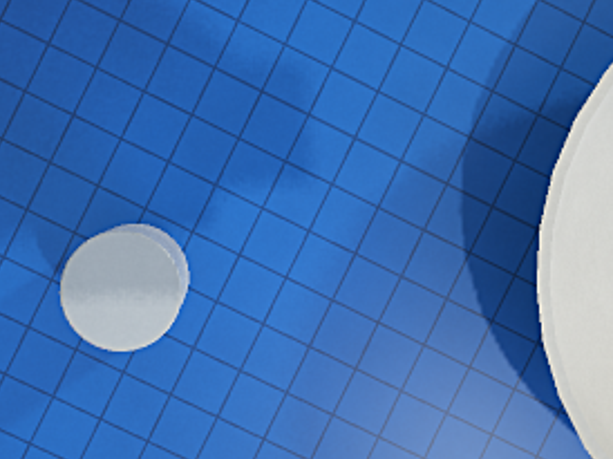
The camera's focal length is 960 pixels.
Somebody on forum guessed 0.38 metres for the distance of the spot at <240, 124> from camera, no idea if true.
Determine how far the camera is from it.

It's roughly 0.25 metres from the lens.

